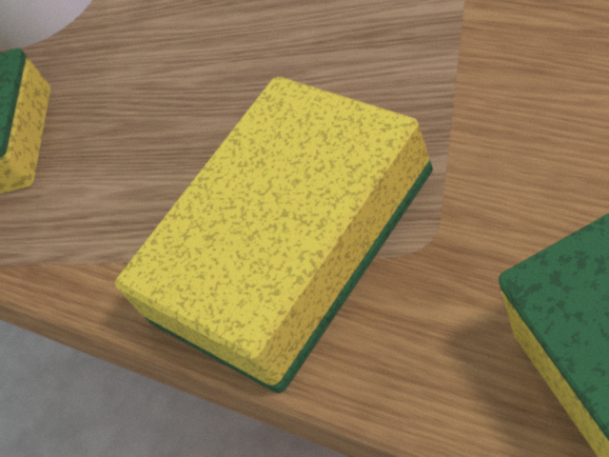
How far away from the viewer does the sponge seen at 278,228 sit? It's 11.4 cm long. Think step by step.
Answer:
Actual size = 11.4 cm (as stated)
Endpoints: (192, 347), (357, 101)
Size in pixels = √((357 − 192)² + (347 − 101)²) = 296 px
Focal length ≈ 920 px
Distance from the camera = focal length × actual size / size in pixels = 920 × 11.4 / 296 = 35.4 cm
